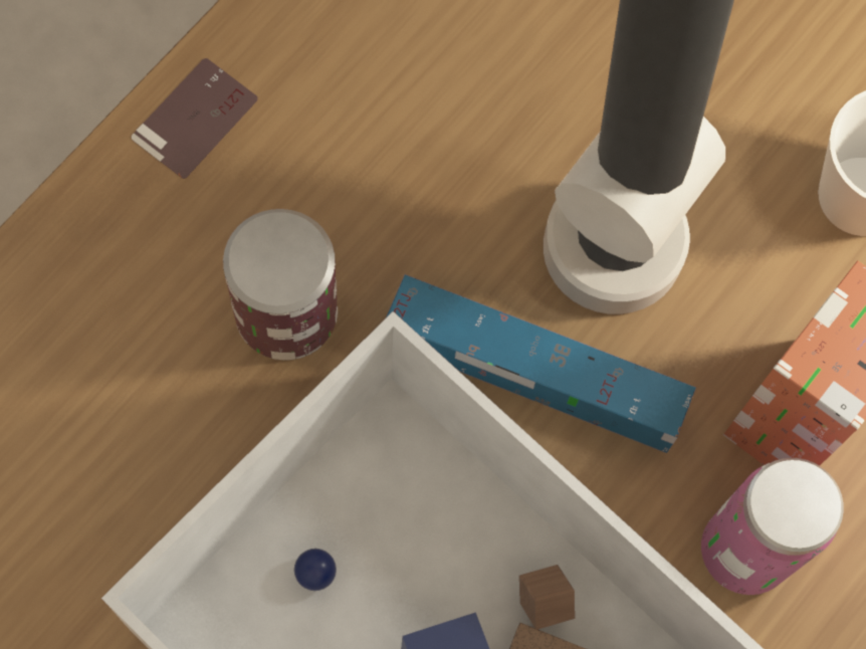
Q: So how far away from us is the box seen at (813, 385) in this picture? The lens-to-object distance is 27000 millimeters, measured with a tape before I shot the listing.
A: That 27000 millimeters doesn't fit this picture. I'd estimate 1058 millimeters.
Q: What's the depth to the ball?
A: Approx. 1159 millimeters
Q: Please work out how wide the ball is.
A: Approx. 28 millimeters
